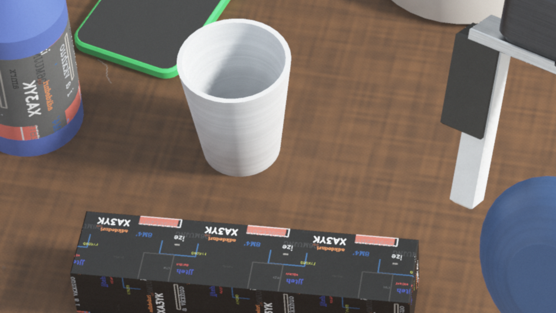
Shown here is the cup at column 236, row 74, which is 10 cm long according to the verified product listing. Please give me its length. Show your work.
Physical span ≈ 10.0 cm (your figure)
There's nothing to calculate: the length is 10.0 cm.
